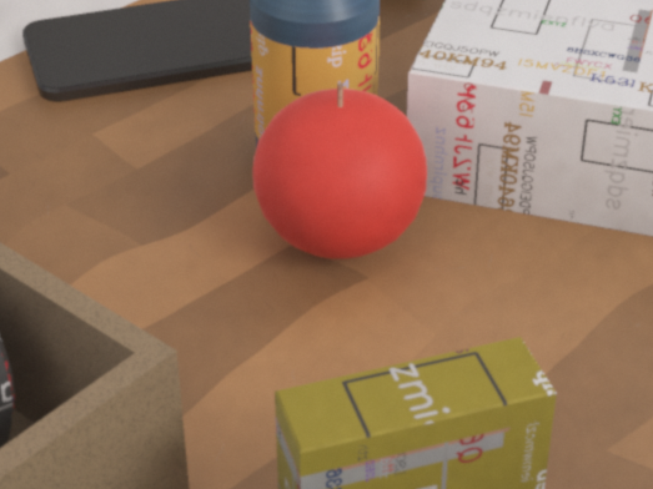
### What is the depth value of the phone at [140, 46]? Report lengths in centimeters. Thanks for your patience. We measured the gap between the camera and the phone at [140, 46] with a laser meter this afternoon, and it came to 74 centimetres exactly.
74 centimetres

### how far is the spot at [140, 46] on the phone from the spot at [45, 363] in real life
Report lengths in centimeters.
27.8 centimetres

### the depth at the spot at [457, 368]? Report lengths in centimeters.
43.9 centimetres

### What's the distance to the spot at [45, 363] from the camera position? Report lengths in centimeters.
50.2 centimetres

